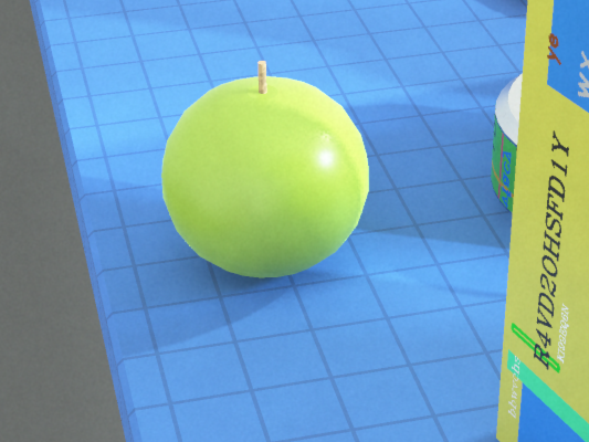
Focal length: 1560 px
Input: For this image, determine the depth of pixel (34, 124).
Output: around 228.7 centimeters
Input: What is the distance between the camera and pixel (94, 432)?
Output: around 170.8 centimeters
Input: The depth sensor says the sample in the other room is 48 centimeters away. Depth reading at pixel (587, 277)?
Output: around 36.7 centimeters
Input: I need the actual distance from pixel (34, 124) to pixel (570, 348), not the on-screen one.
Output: around 196.5 centimeters
